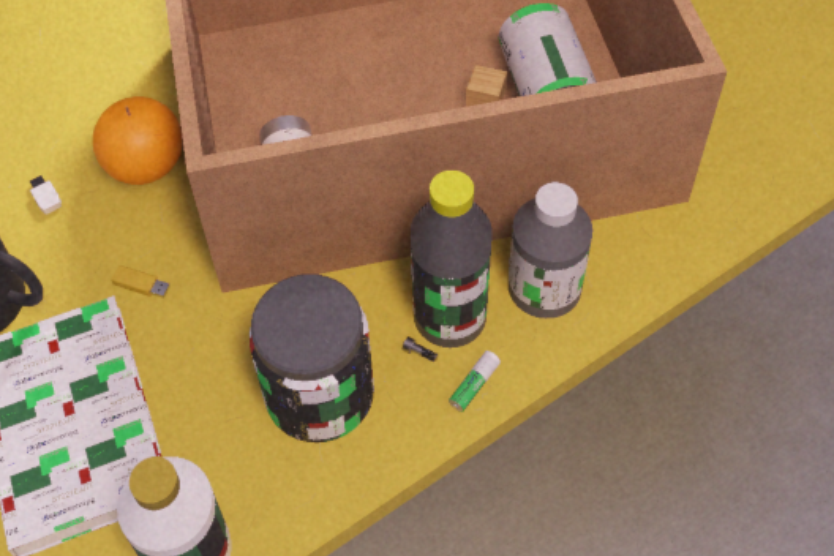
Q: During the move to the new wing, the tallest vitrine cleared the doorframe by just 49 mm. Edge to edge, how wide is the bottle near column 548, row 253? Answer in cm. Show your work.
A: Distance from the camera ≈ 87.3 cm
Endpoints: (510, 246), (587, 254)
Size in the image = √((587 - 510)² + (254 - 246)²) = 77 px
Focal length ≈ 1170 px
True size = distance from the camera · size in the image / focal length = 87.3 · 77 / 1170 = 5.7 cm
